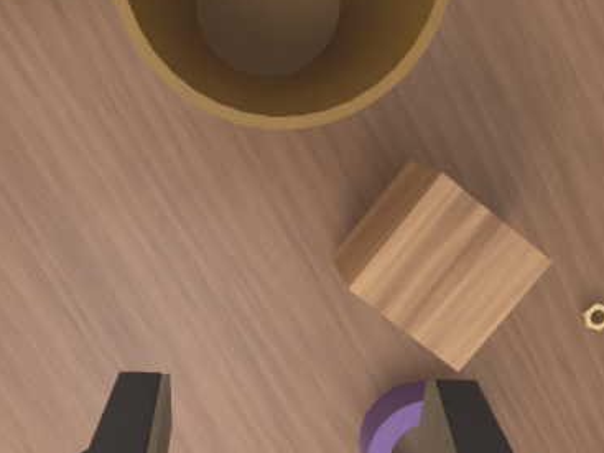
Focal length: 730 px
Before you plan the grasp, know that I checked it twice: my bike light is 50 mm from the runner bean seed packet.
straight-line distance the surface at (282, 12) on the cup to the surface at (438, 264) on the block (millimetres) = 105
